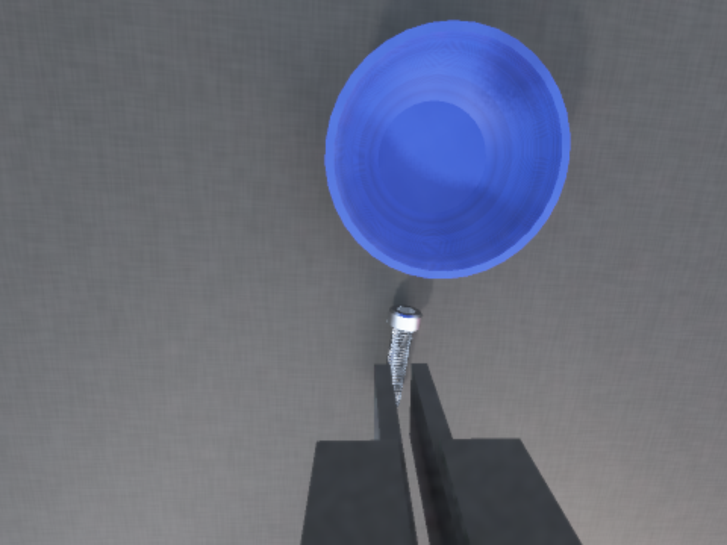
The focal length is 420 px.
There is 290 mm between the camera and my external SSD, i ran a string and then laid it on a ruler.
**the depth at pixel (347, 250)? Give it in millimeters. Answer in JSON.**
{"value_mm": 189}

